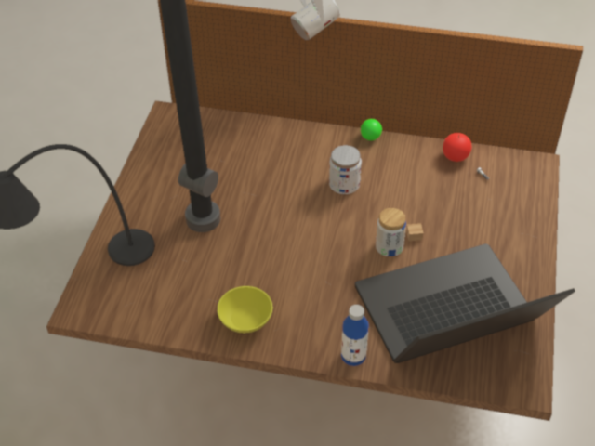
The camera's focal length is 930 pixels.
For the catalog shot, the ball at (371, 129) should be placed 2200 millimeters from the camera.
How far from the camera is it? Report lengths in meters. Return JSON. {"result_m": 2.44}
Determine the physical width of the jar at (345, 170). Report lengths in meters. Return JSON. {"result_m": 0.08}
